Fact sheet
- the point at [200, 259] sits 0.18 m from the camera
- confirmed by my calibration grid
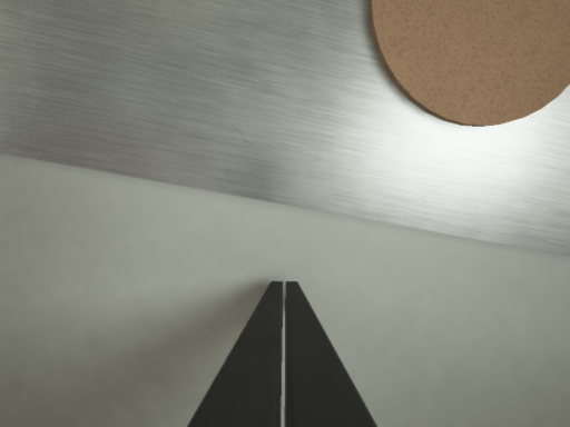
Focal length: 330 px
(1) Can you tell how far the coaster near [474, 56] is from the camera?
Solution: 0.172 m
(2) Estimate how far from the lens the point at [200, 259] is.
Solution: 0.18 m
